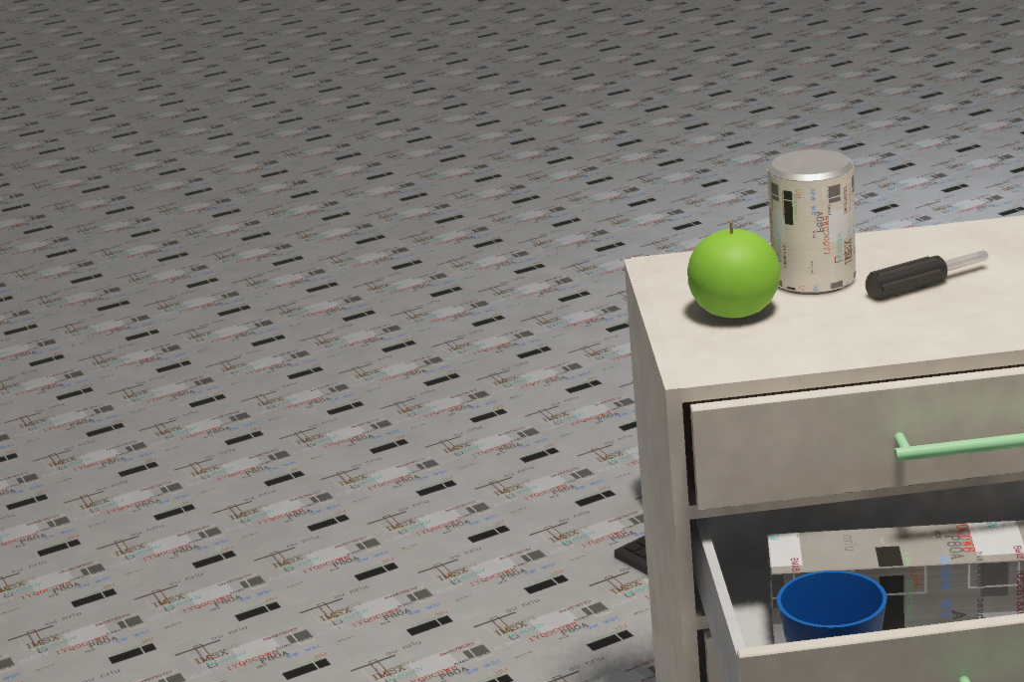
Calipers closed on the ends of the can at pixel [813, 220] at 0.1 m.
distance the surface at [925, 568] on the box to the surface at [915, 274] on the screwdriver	0.22 m.
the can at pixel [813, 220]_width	0.06 m.
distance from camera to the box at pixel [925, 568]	1.27 m.
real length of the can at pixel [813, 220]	0.1 m.
